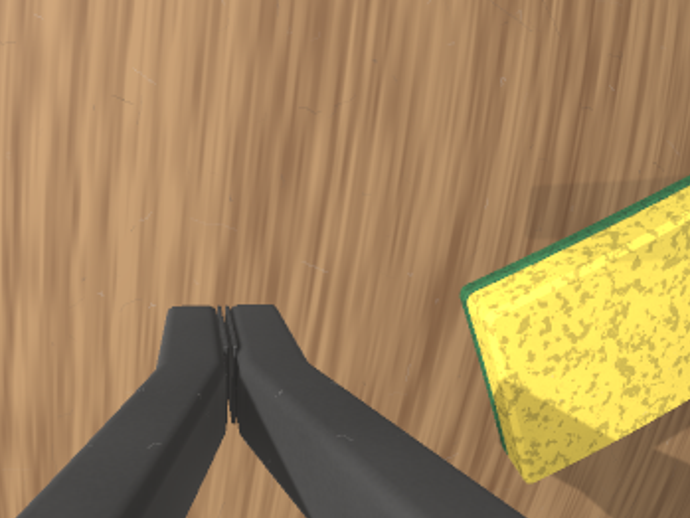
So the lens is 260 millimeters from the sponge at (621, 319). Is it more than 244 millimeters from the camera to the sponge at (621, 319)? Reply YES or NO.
YES
